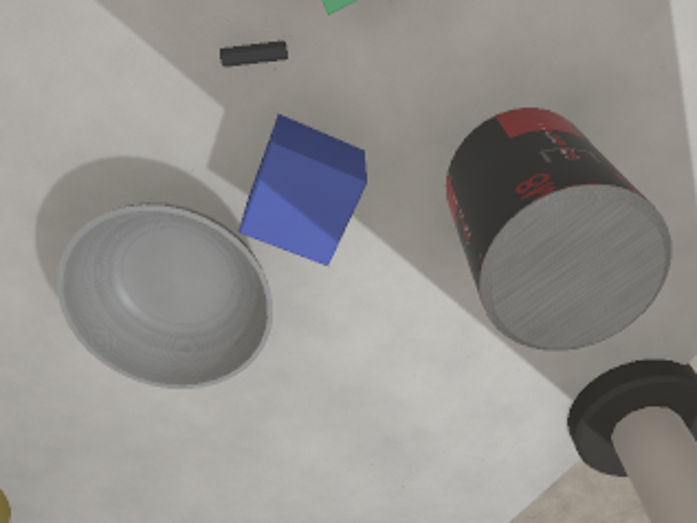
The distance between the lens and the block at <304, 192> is 30.5 cm.
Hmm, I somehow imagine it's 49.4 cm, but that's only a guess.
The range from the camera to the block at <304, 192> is 30.5 cm.
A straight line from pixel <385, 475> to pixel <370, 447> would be 3.2 cm long.
